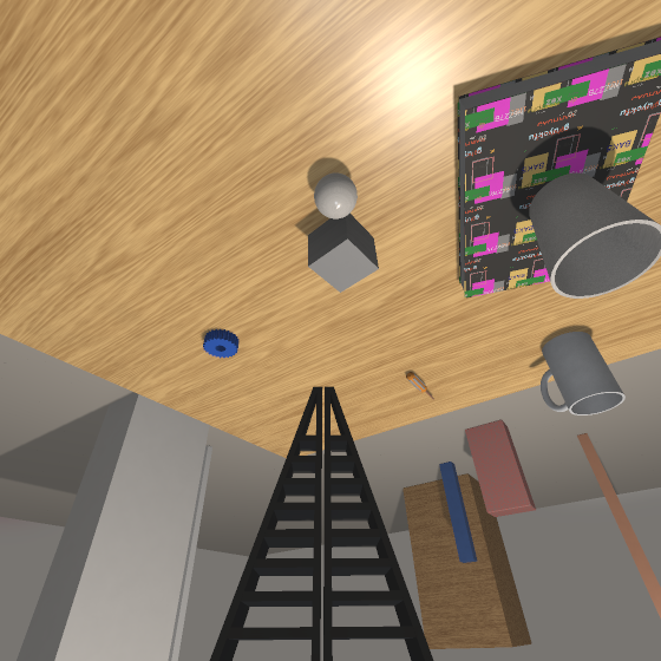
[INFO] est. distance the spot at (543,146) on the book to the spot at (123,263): 43.2cm.
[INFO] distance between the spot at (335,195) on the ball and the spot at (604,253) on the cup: 24.4cm.
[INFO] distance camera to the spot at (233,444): 238.9cm.
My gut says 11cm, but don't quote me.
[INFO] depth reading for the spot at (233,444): 238.9cm.
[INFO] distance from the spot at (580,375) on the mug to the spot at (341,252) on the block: 38.9cm.
